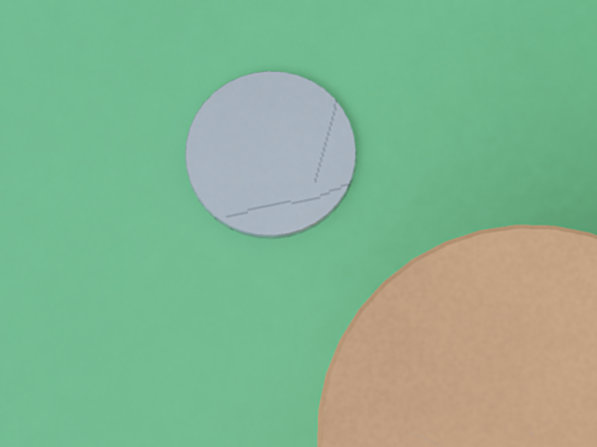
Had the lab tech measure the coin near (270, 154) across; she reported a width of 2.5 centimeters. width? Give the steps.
Real size ≈ 2.5 cm (as stated)
No estimate is needed, so the answer is 2.5 cm.
